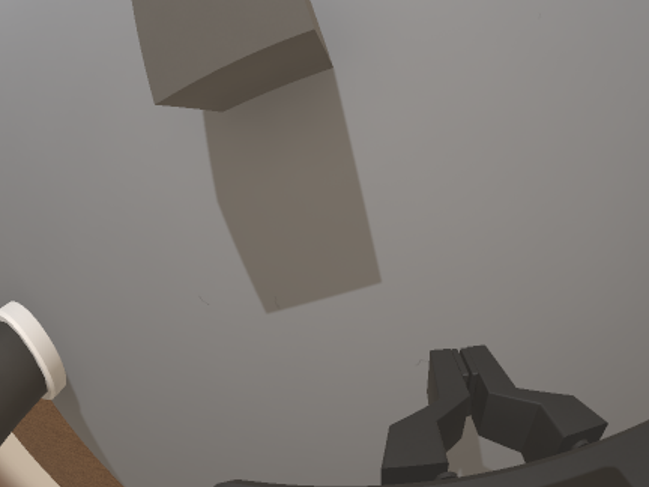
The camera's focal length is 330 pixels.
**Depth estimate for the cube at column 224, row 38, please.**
About 2.9 inches.

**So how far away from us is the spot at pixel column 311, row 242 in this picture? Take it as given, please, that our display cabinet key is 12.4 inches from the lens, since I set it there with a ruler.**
About 5.6 inches.

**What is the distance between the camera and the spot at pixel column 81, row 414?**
About 8.8 inches.

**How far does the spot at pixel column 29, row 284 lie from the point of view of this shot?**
About 7.1 inches.

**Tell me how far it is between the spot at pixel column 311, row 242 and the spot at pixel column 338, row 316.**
About 1.5 inches.

